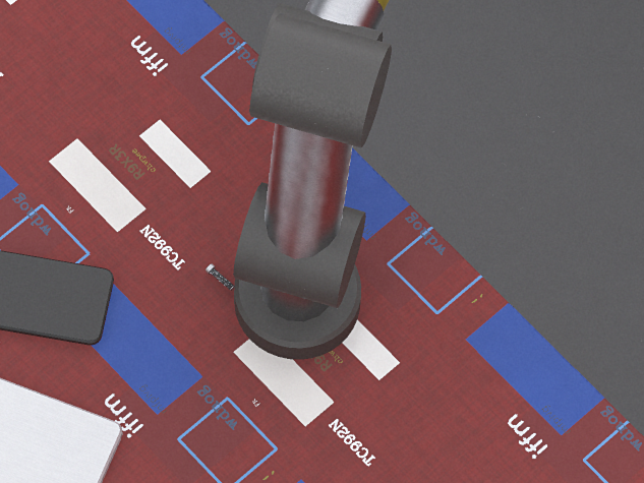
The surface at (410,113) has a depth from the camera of 4 metres.
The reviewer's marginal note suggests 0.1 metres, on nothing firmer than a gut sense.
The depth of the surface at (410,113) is 4 metres.
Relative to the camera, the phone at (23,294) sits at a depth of 3.1 metres.
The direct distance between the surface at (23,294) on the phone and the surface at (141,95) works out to 0.2 metres.
